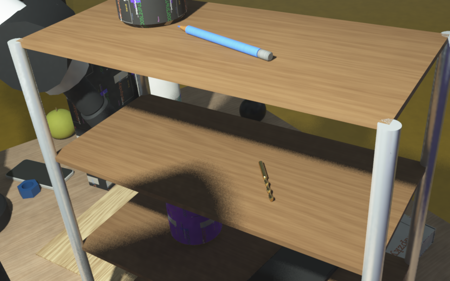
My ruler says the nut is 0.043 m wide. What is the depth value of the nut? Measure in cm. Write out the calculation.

Real size ≈ 4.3 cm (as stated)
Edge pixels: (19, 192), (38, 185)
Size in pixels = √((38 - 19)² + (192 - 185)²) = 20 px
Focal length ≈ 520 px
Distance from the camera = focal length × real size / size in pixels = 520 × 4.3 / 20 = 111.8 cm
